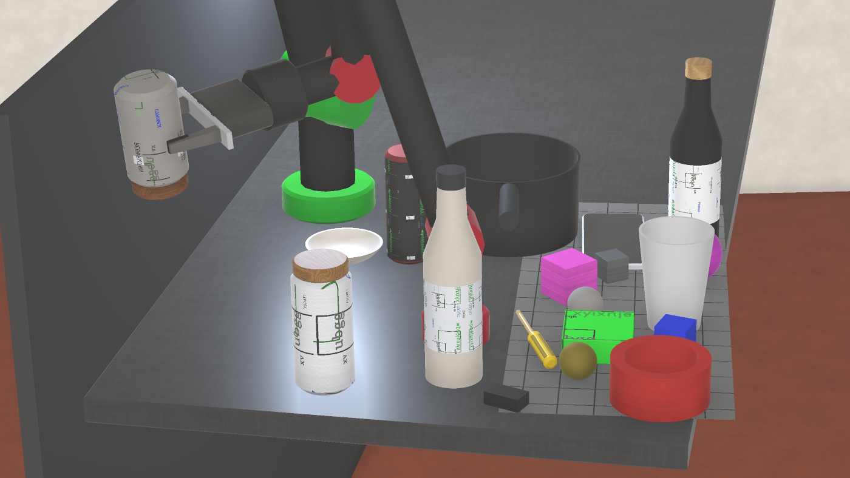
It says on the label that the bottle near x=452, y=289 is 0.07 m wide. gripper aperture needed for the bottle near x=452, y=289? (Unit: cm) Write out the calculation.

Physical size: about 7.0 cm (from the question)
No estimate is needed, so the answer is 7.0 cm.
